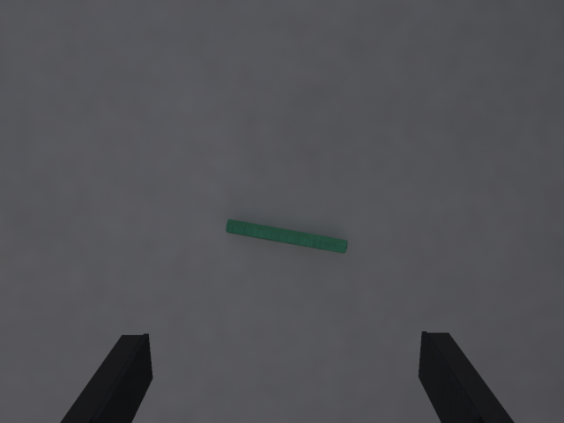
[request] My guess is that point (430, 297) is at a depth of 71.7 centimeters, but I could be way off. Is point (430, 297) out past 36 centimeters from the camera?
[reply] No.
